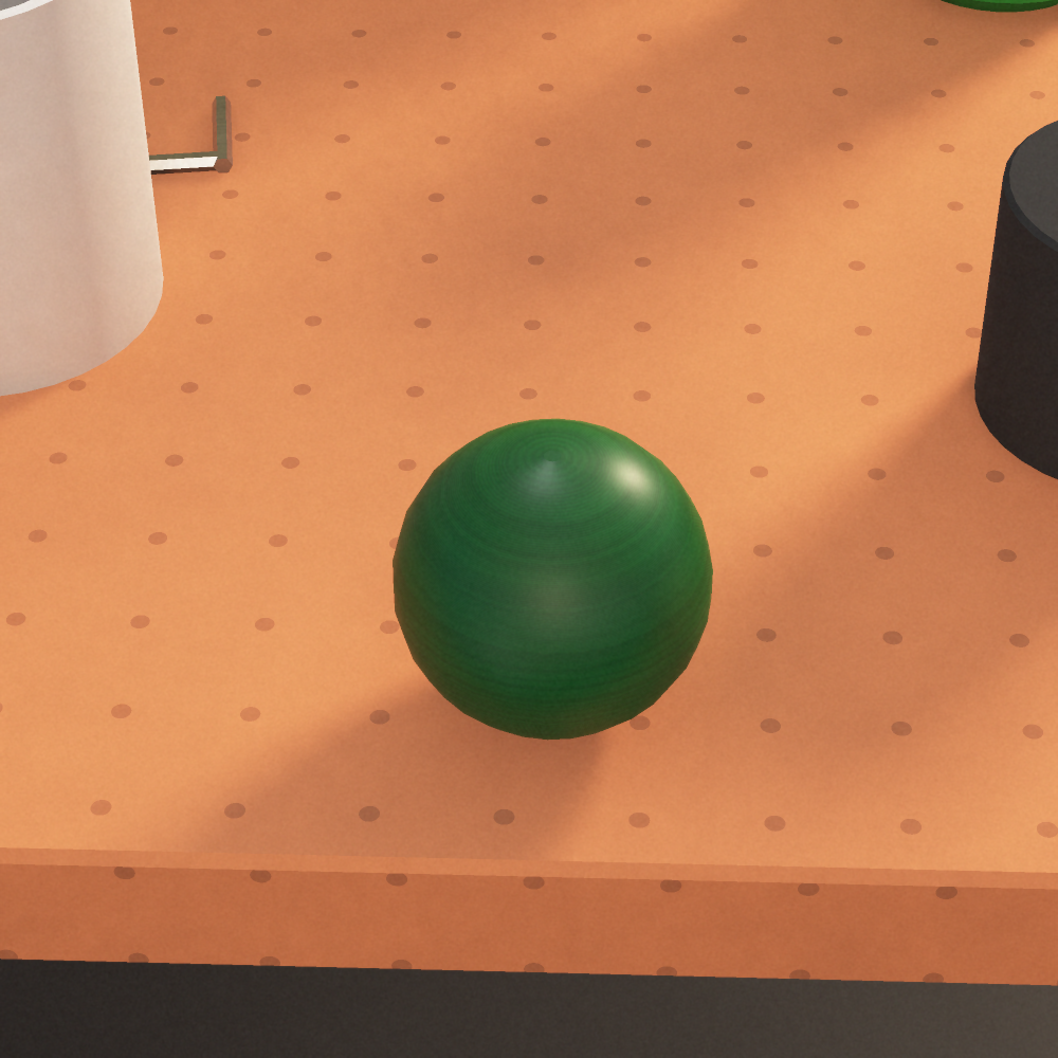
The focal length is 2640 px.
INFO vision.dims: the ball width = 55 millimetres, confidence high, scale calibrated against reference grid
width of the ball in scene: 55 millimetres
